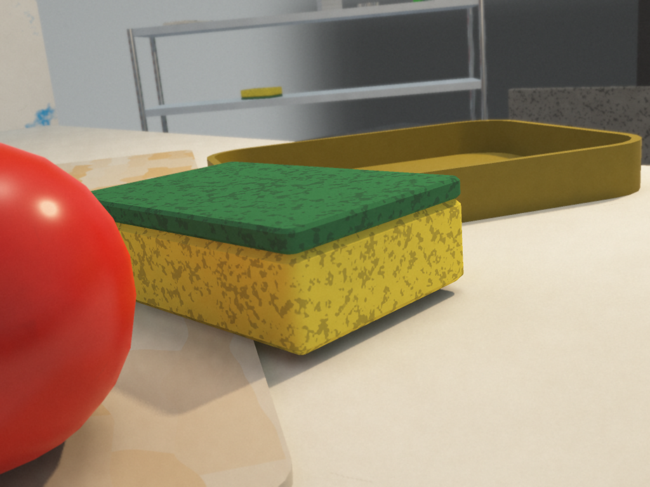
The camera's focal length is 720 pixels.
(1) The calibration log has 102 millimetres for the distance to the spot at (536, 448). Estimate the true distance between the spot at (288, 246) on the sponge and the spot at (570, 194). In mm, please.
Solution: about 145 millimetres
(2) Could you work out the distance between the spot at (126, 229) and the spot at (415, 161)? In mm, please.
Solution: about 204 millimetres
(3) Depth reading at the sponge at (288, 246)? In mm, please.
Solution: about 128 millimetres
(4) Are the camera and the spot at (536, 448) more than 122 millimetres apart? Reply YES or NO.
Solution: NO
